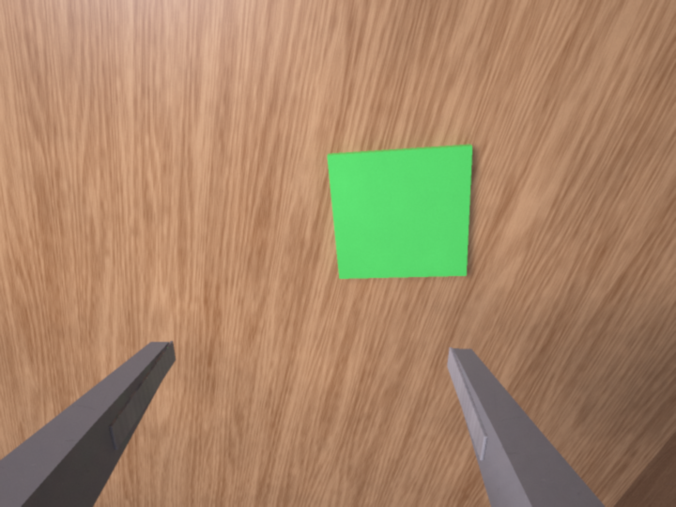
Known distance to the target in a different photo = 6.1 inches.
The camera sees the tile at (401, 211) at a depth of 8.1 inches.
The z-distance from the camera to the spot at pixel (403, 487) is 11.8 inches.
